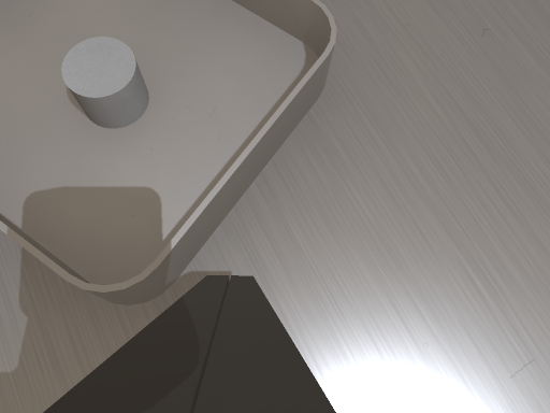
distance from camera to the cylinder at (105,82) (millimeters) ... 161
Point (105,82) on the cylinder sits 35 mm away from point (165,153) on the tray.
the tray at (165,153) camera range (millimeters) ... 188
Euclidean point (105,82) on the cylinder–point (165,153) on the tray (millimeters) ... 35
